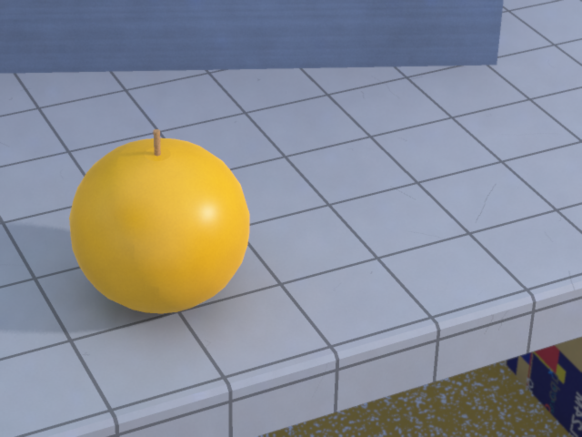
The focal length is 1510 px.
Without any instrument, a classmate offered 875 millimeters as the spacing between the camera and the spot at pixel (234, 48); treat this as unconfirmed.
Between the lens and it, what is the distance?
757 millimeters, roughly.

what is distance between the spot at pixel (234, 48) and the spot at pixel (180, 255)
I'd say 224 millimeters.

